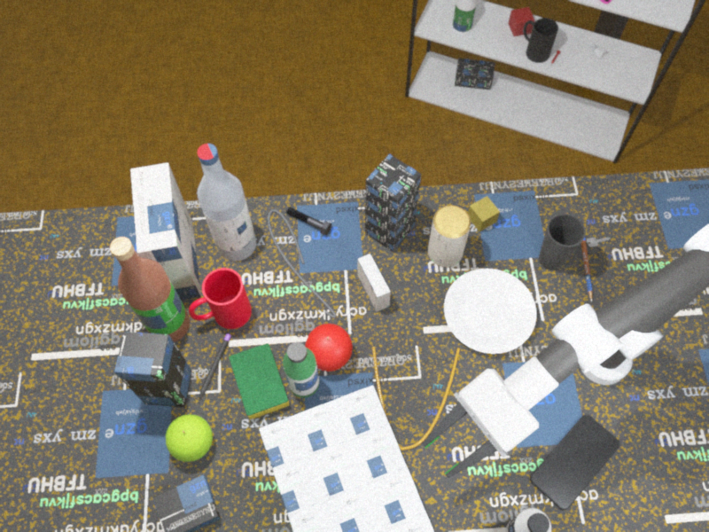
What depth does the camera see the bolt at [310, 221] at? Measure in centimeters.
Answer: 140.4cm.
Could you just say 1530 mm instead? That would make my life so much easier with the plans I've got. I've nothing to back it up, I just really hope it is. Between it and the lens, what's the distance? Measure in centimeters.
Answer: 140.4cm.
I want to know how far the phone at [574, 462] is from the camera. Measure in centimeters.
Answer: 120.9cm.
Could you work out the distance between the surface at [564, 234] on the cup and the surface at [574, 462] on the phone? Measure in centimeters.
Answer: 40.6cm.
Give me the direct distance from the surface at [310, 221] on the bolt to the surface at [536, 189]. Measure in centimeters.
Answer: 45.4cm.
